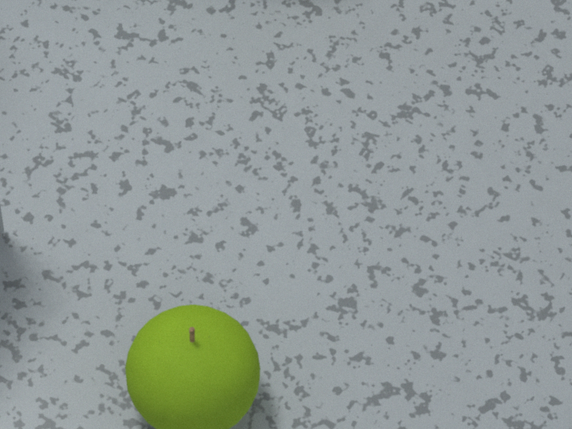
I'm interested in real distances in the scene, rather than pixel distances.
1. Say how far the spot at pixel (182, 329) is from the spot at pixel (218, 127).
172 mm
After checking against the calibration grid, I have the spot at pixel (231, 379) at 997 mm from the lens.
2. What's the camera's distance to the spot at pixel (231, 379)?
997 mm
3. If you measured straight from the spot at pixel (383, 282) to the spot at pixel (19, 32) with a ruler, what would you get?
253 mm
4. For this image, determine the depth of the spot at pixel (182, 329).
1001 mm
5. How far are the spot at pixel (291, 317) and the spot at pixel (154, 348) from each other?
100 mm
